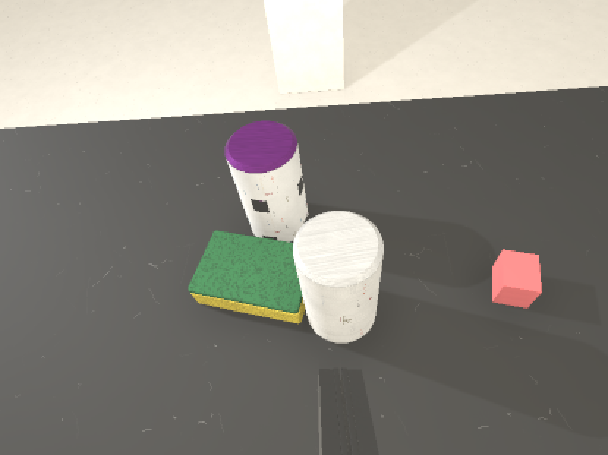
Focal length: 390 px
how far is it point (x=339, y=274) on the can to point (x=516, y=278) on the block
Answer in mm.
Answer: 183 millimeters.
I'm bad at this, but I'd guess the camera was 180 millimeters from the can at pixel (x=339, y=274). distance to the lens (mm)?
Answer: 269 millimeters.
